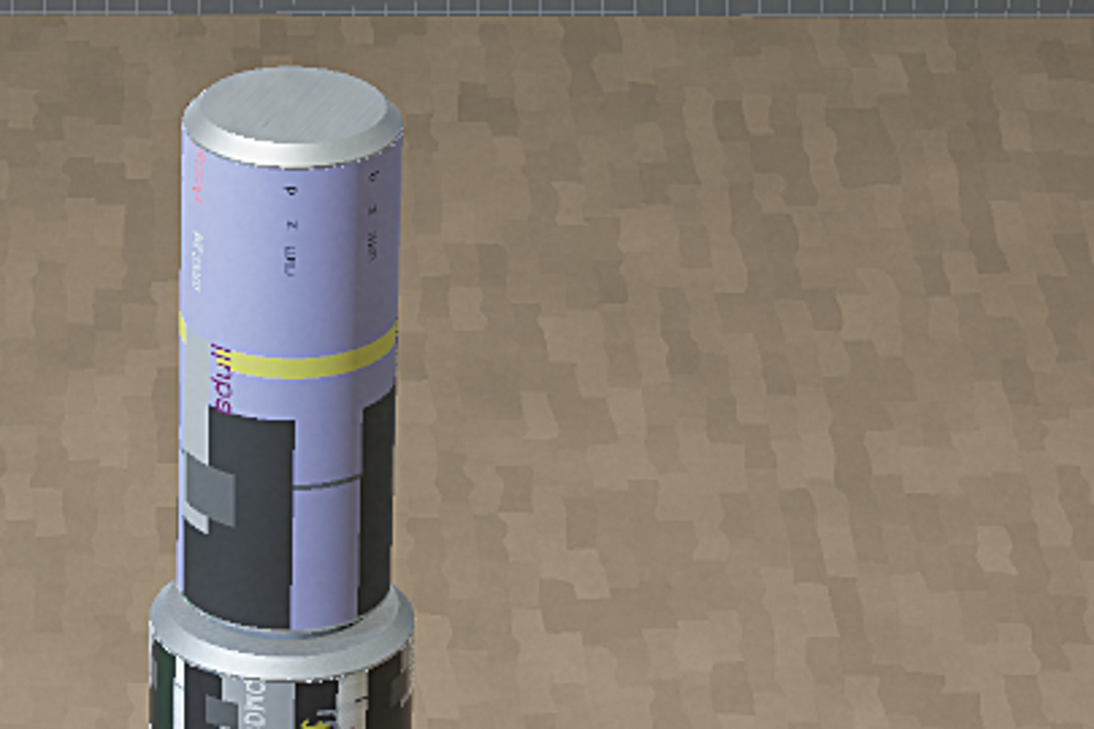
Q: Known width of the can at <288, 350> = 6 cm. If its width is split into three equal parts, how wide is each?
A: 2 cm
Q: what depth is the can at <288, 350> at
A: 216 cm
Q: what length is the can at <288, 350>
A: 16 cm
